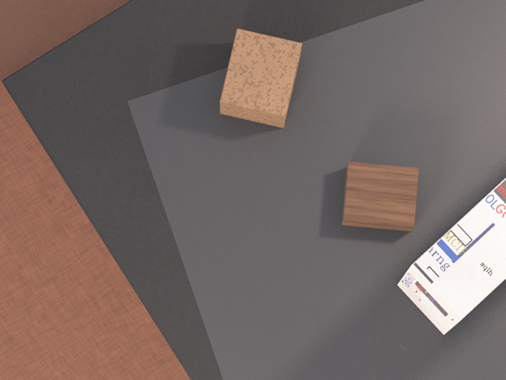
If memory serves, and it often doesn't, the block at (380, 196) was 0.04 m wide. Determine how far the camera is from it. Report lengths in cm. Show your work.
True size ≈ 6.3 cm
Edge pixels: (345, 193), (415, 199)
Size in pixels = √((415 - 345)² + (199 - 193)²) = 70 px
Focal length ≈ 2230 px
Depth = focal length · true size / size in pixels = 2230 · 6.3 / 70 = 200.7 cm
